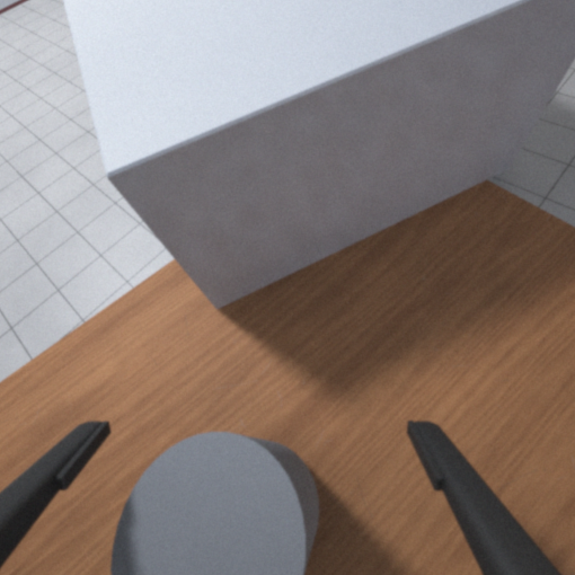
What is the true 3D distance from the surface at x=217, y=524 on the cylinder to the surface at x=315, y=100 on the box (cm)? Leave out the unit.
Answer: 11.8
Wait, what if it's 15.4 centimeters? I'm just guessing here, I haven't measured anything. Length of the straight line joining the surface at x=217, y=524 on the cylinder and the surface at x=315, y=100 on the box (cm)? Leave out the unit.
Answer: 11.8
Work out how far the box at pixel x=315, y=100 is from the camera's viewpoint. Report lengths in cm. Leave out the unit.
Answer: 9.6
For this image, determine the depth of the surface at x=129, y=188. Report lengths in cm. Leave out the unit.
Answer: 9.3
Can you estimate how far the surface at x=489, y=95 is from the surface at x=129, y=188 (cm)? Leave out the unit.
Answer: 14.2
